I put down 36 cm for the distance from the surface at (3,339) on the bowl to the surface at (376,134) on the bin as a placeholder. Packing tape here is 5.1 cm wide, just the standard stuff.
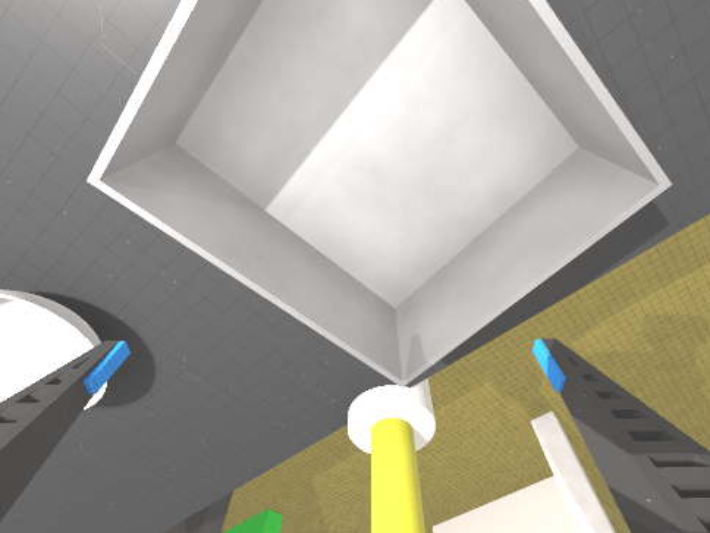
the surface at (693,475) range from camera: 5.9 cm.
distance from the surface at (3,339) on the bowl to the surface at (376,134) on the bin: 36.6 cm.
